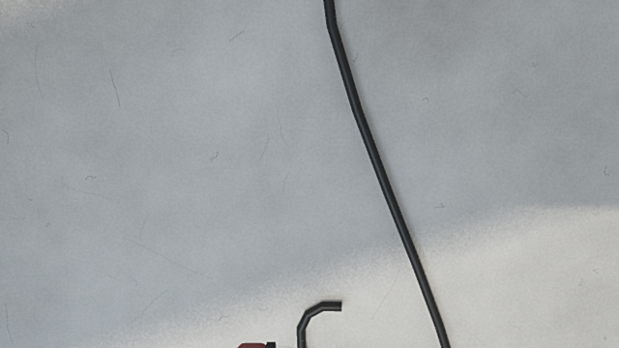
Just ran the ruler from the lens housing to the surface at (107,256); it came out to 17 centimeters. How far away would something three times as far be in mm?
510
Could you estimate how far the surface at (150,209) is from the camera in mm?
166
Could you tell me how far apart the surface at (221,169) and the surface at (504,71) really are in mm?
86
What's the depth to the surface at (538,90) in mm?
159
